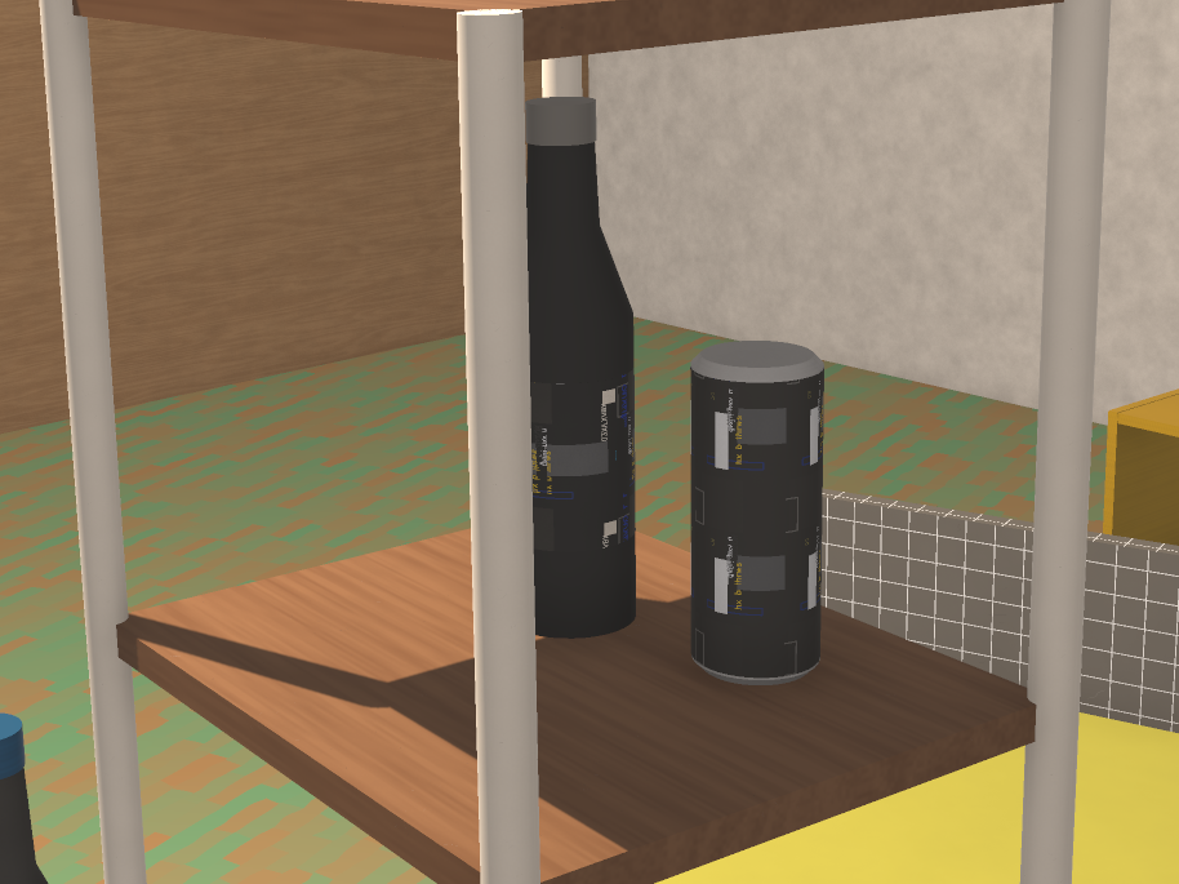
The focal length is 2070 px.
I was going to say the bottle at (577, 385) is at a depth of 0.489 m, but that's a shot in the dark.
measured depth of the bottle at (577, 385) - 0.878 m
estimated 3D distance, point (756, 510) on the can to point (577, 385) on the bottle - 0.097 m
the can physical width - 0.052 m
